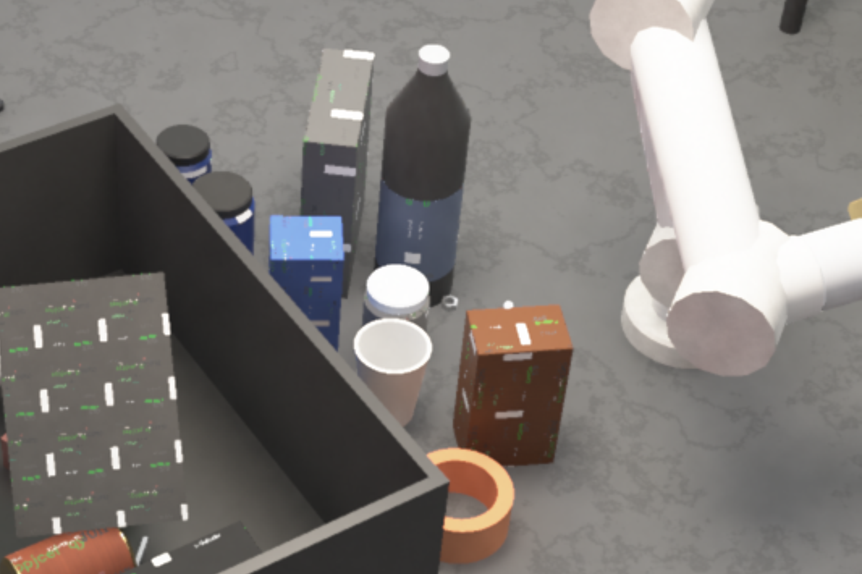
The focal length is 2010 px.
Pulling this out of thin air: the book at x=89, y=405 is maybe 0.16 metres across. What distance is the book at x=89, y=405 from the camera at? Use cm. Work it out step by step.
Physical size ≈ 15.4 cm
Edges: (5, 413), (174, 396)
Size in pixels = √((174 − 5)² + (413 − 396)²) = 170 px
Depth = focal length × physical size ÷ size in pixels = 2010 × 15.4 ÷ 170 = 182.1 cm
